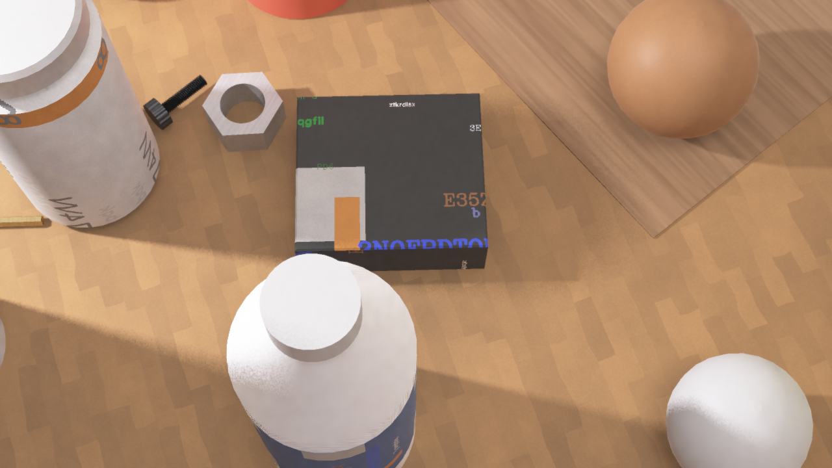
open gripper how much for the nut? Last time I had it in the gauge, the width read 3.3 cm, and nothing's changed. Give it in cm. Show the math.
Physical span ≈ 3.3 cm (from the question)
There's nothing to calculate: the width is 3.3 cm.
